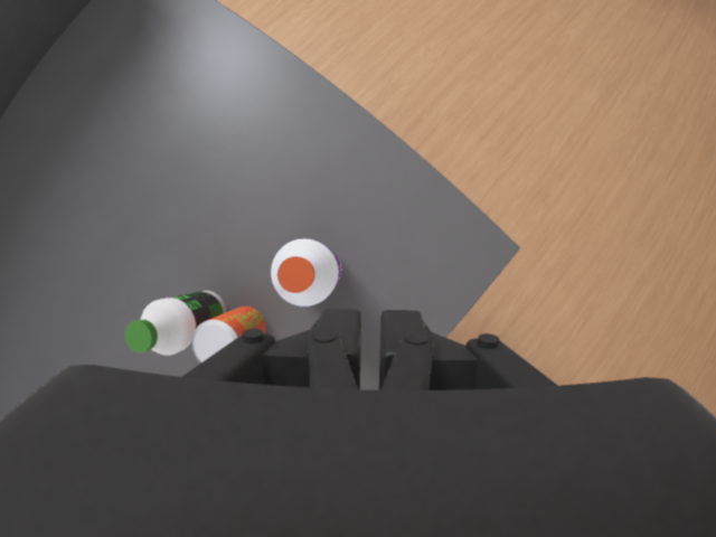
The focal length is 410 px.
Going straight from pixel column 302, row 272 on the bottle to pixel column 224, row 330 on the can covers 12.5 centimeters.
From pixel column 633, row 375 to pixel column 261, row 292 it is 130.9 centimeters.
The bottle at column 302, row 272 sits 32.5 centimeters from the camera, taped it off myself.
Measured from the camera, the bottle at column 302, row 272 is 32.5 centimeters away.
